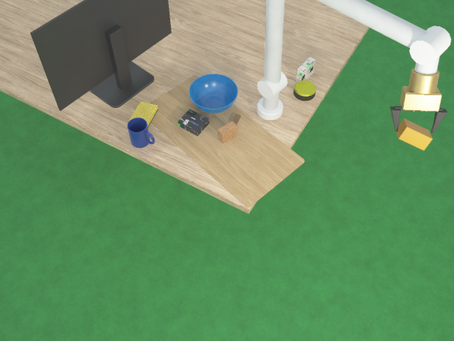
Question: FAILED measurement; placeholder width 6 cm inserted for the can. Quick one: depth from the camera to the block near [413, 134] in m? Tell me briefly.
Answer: I'd say 1.53 meters.

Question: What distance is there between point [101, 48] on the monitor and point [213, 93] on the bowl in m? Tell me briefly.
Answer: Close to 0.45 meters.

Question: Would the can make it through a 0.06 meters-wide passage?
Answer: no

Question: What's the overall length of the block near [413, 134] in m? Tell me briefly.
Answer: It comes to about 0.1 meters.

